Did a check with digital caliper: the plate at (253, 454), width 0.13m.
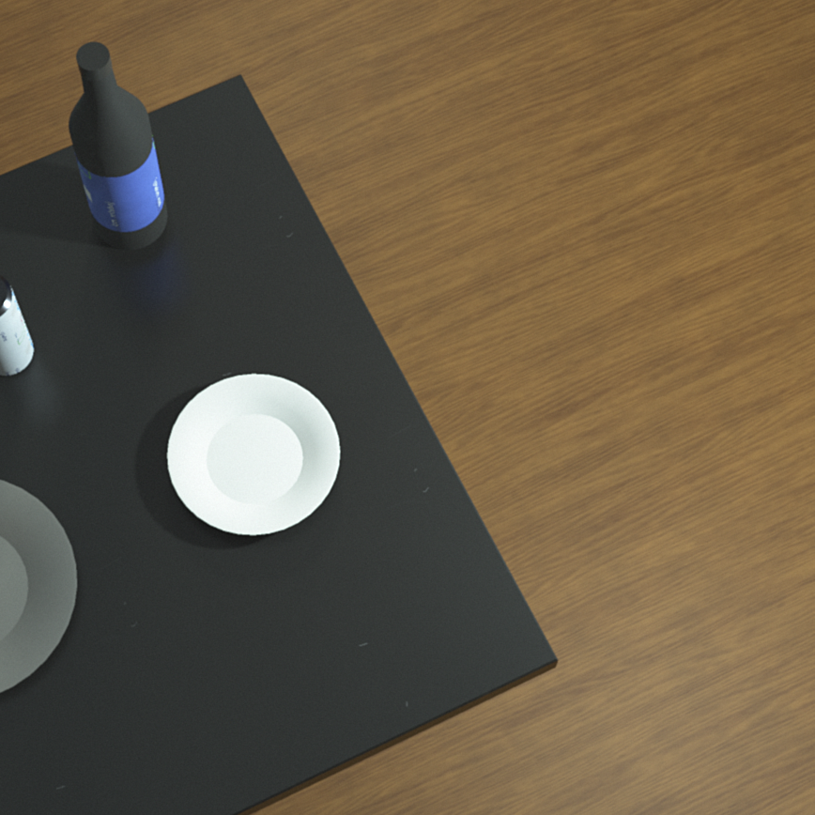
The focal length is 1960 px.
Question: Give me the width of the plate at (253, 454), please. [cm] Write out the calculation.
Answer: True size ≈ 13.0 cm (as stated)
There's nothing to calculate: the width is 13.0 cm.
